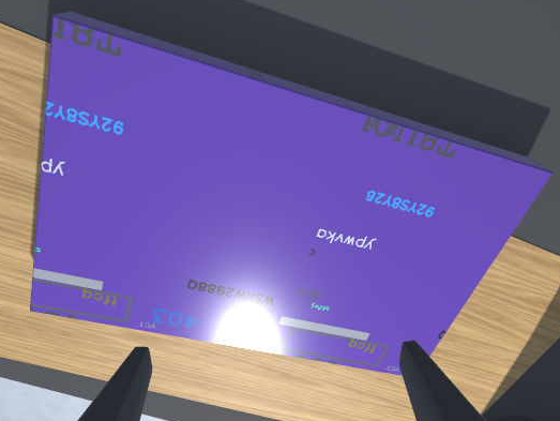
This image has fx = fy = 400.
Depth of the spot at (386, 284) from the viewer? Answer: Around 0.228 m.
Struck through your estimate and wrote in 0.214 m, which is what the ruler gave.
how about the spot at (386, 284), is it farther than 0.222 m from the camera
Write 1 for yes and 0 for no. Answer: 0
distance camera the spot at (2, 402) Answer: That's 1.395 m.
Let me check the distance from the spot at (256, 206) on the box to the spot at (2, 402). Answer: I get 1.661 m.
